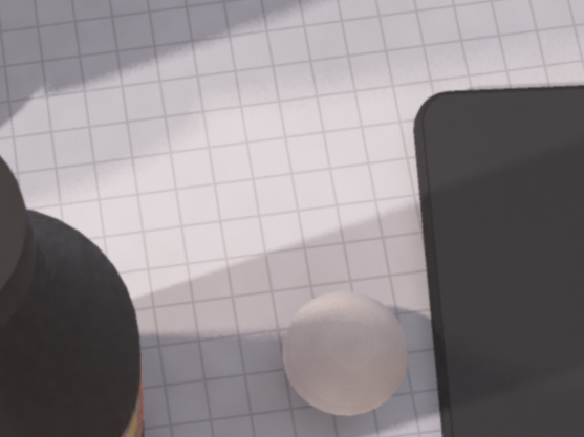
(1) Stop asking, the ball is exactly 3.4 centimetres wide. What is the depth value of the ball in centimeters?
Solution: 38.3
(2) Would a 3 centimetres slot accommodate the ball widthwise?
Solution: nope
